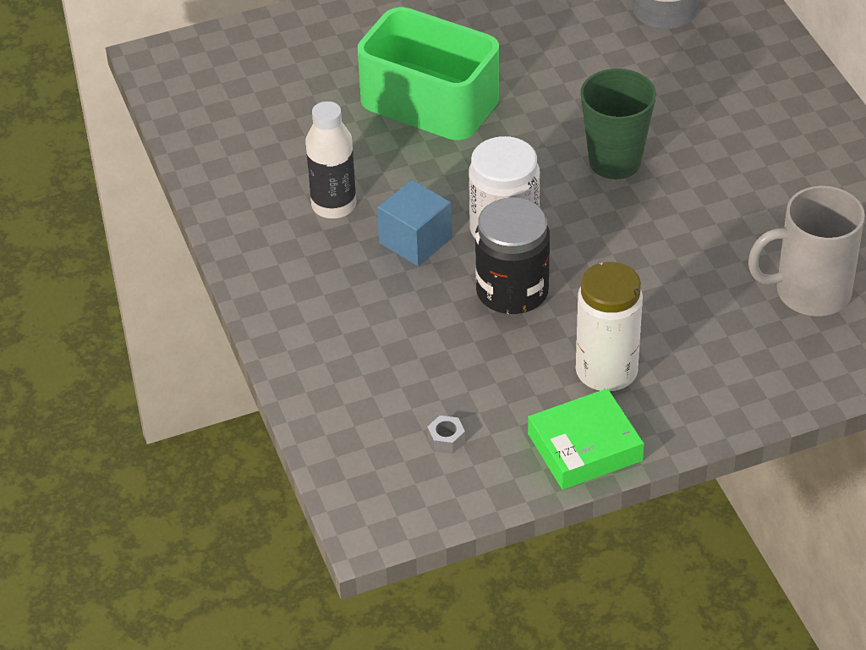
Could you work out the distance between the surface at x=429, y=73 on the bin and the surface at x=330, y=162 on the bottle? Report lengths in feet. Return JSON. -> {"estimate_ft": 0.9}
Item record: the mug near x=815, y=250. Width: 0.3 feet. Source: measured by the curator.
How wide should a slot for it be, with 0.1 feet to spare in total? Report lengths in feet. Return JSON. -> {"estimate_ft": 0.4}
